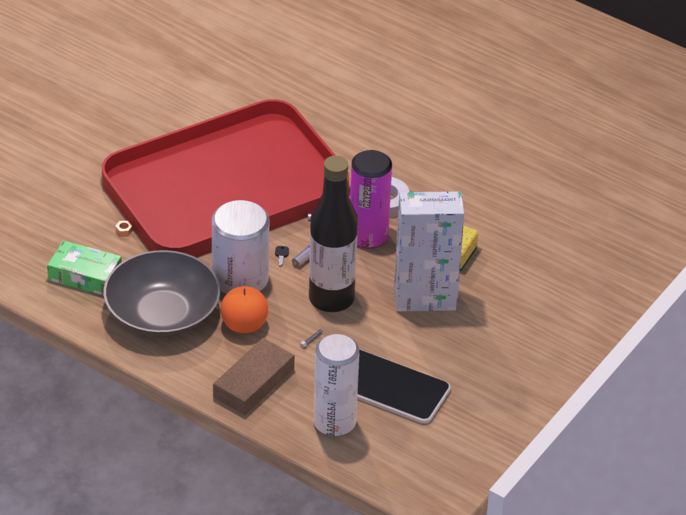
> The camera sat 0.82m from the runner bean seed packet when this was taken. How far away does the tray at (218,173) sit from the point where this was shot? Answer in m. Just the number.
3.77
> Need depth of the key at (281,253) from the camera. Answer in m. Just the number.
3.66
